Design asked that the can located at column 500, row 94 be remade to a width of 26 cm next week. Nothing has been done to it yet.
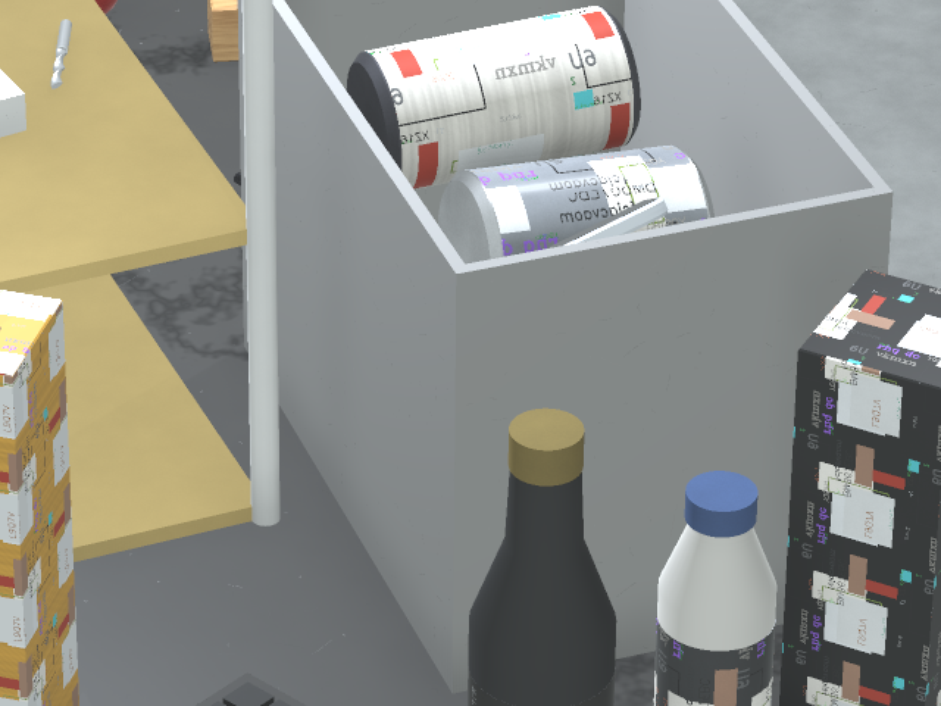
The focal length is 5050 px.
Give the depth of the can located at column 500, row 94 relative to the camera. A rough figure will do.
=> roughly 228 cm
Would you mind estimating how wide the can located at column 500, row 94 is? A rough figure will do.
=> roughly 6 cm
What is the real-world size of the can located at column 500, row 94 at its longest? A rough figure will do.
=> roughly 13 cm
